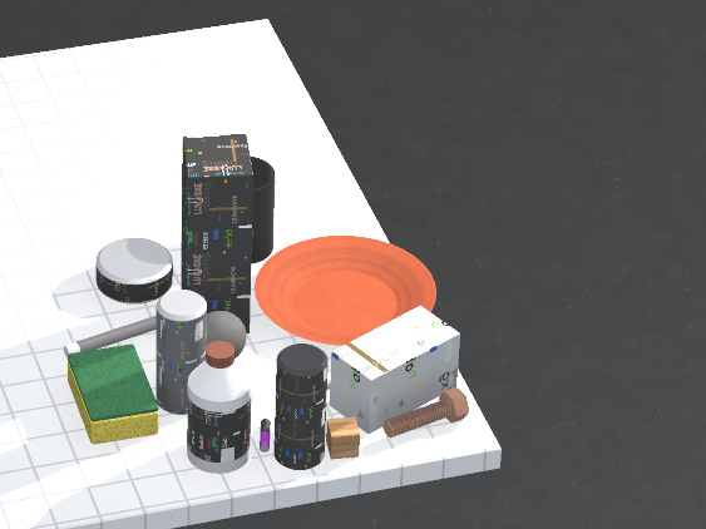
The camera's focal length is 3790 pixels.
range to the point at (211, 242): 13.4 feet
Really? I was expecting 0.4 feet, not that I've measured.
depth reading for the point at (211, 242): 13.4 feet
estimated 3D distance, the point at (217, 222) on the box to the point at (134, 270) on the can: 0.5 feet
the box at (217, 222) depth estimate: 13.3 feet
